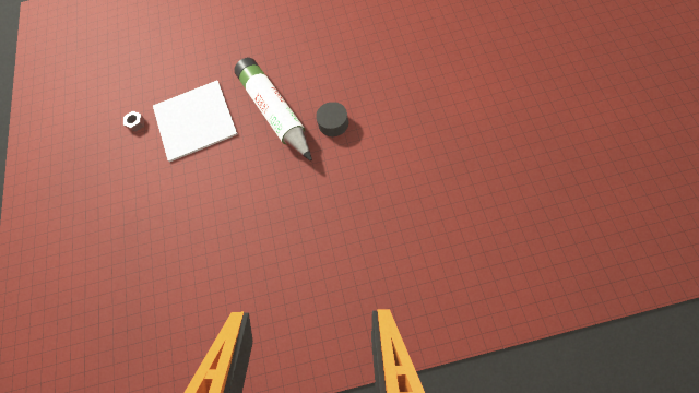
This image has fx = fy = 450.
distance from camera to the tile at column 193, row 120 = 13.4 inches
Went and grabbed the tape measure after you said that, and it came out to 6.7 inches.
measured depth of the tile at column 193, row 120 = 6.7 inches
